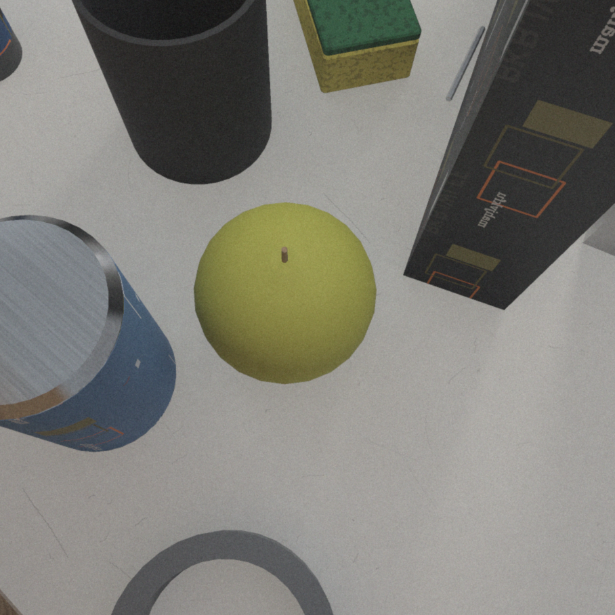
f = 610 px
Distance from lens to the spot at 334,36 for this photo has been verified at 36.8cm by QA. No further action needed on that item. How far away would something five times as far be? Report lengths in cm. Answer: 184
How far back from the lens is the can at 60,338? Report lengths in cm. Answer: 22
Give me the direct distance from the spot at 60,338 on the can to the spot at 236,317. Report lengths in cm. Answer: 7.9
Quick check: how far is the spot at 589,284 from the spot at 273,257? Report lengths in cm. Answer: 20.7
